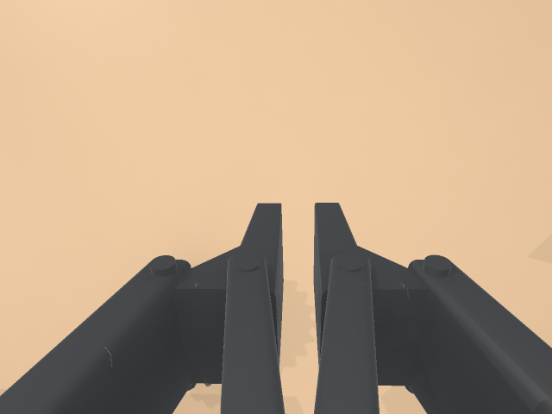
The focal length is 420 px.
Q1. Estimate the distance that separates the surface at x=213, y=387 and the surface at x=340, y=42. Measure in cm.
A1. 13.8

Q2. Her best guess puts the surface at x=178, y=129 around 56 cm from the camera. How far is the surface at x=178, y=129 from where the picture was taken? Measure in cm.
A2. 16

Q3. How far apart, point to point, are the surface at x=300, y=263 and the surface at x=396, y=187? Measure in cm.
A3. 4.6

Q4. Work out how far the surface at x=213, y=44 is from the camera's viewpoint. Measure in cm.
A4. 15.9

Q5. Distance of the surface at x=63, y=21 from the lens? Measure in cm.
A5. 16.2

